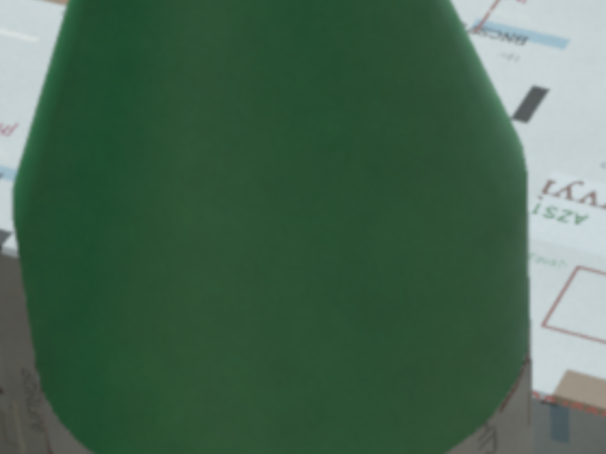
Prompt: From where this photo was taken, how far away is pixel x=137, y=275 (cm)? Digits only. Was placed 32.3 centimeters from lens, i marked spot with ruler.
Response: 32.3

